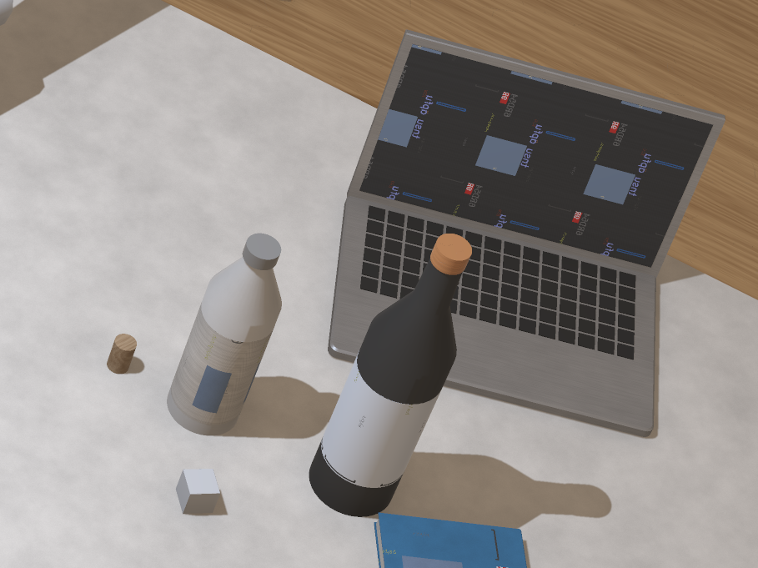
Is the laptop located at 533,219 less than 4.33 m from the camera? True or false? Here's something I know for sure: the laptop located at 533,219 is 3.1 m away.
True
